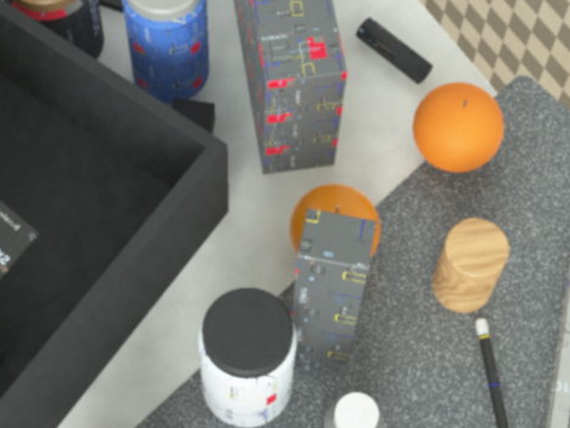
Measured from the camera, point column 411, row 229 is 44in away.
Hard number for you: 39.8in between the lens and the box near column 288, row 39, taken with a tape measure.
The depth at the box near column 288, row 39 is 39.8in.
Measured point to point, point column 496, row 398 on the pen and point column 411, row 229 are 6.2in apart.
